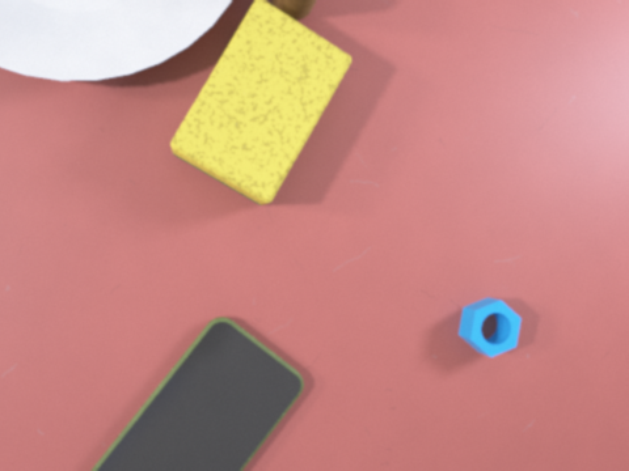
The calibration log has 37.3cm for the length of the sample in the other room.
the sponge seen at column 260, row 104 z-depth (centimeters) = 32
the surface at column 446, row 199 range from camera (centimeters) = 37.8
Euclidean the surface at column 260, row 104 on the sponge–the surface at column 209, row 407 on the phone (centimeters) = 18.1
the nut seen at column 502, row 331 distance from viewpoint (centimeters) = 37.8
